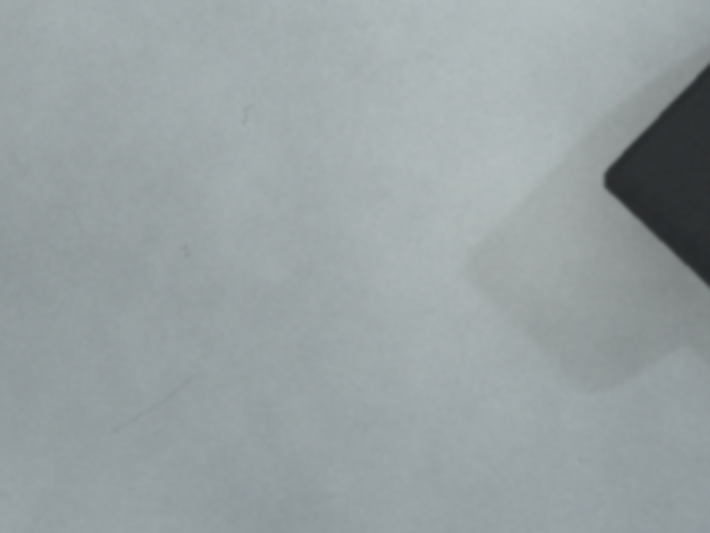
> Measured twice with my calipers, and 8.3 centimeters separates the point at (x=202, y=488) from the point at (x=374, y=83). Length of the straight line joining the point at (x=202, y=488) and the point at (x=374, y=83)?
8.3 centimeters
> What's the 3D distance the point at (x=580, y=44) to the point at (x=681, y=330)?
5.1 centimeters
